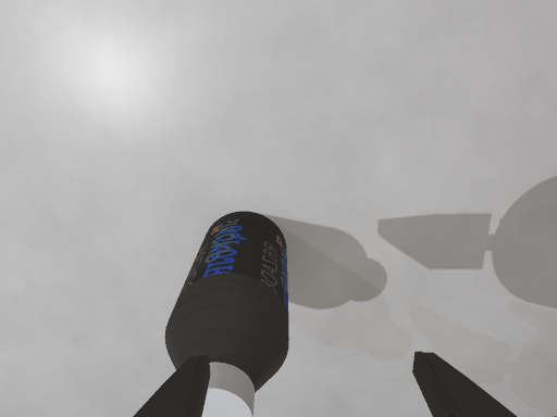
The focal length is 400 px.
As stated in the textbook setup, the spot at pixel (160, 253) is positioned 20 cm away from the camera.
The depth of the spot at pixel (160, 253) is 20 cm.
